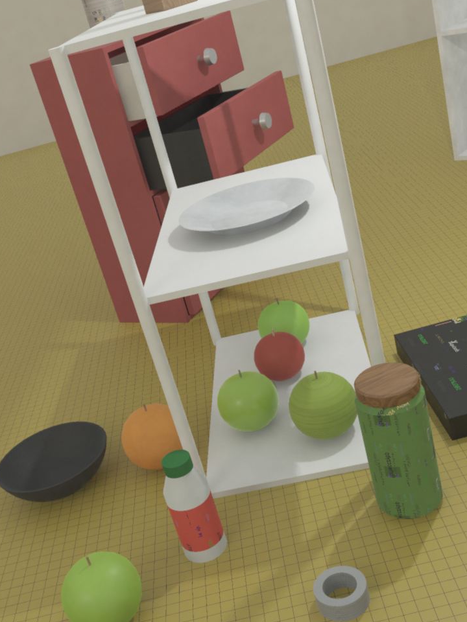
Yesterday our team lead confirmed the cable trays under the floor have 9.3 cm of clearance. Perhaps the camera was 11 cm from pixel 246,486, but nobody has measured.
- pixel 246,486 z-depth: 91.1 cm
